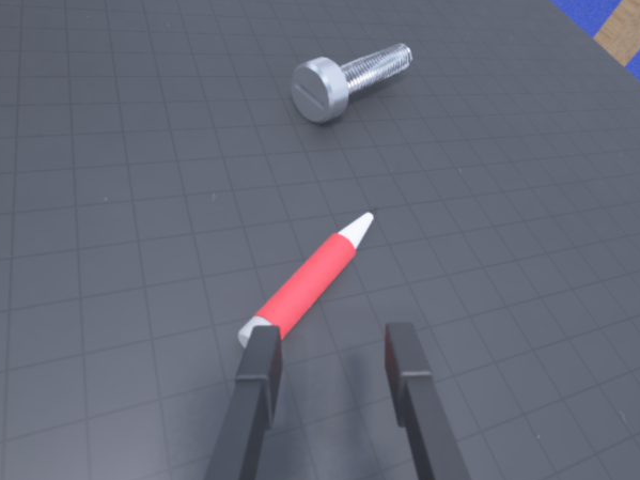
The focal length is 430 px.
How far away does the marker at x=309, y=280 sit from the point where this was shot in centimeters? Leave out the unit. 19.6
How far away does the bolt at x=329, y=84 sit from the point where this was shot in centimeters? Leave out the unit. 25.7
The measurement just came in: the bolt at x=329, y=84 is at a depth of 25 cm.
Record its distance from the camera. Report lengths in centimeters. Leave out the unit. 25
